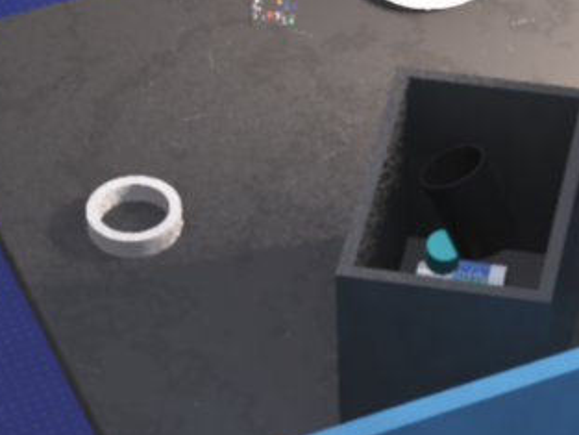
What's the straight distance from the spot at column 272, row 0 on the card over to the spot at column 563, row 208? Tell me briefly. ~0.68 m
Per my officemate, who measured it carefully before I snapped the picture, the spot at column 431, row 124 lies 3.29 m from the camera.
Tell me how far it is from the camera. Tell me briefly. According to the information above, 3.29 m.
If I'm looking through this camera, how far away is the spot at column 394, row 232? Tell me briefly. The depth is 3.3 m.
